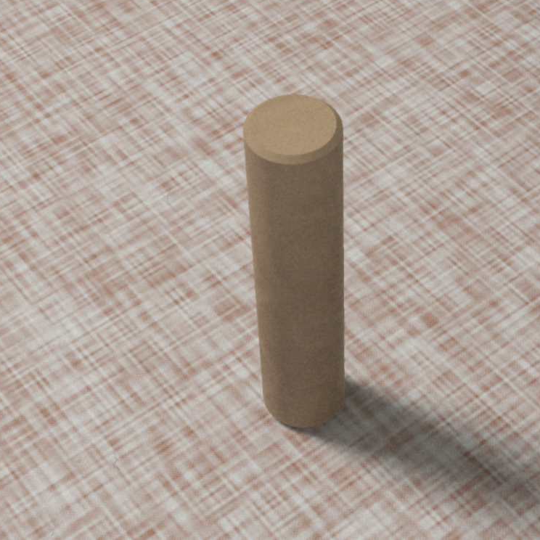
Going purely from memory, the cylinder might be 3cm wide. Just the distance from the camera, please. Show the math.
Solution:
Real size ≈ 1.8 cm
Edge pixels: (253, 261), (343, 260)
Size in pixels = √((343 - 253)² + (261 - 260)²) = 90 px
Focal length ≈ 1460 px
Depth = focal length · real size / size in pixels = 1460 · 1.8 / 90 = 29.2 cm
